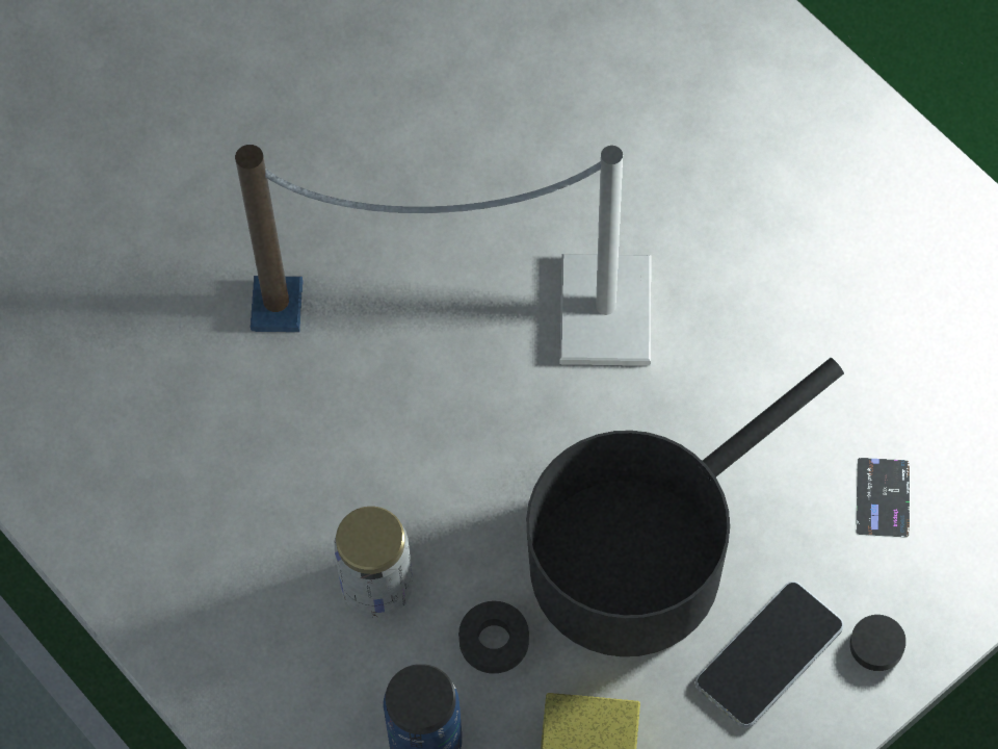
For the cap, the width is 0.05m.
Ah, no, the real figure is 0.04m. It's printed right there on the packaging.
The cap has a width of 0.04m.
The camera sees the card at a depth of 2.14m.
